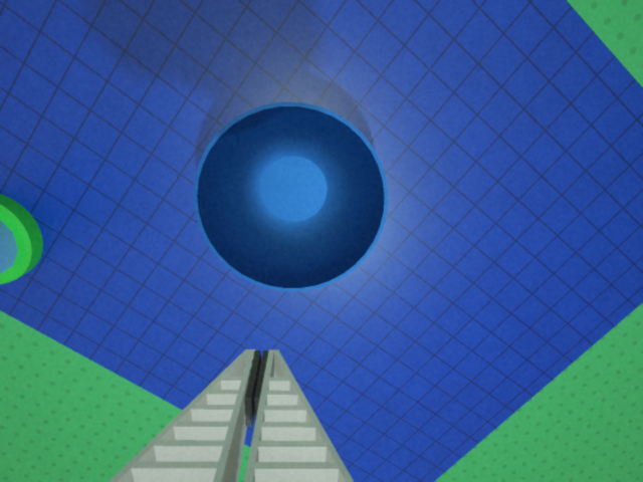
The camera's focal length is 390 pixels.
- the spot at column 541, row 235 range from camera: 40.3 cm
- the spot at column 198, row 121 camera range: 35.3 cm
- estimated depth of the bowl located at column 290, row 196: 37.5 cm
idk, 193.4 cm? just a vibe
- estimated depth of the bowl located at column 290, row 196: 37.5 cm
